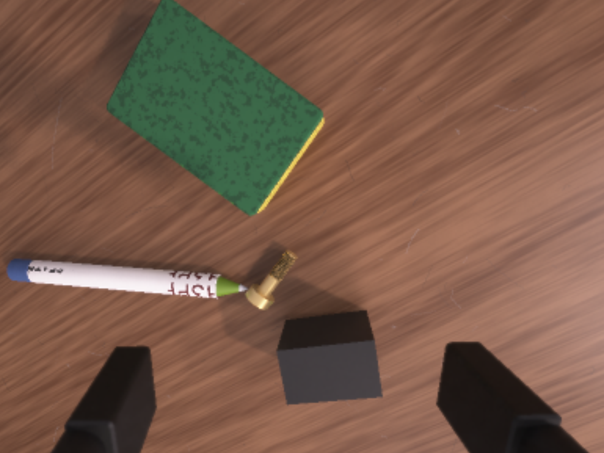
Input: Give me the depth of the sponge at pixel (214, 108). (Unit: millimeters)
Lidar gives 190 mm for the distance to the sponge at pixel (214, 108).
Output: It's 190 mm.
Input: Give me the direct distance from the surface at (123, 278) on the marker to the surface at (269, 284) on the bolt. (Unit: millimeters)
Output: It comes to 84 mm.
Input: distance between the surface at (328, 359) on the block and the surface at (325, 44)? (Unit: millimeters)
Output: 153 mm
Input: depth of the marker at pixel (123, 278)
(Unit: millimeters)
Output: 220 mm.
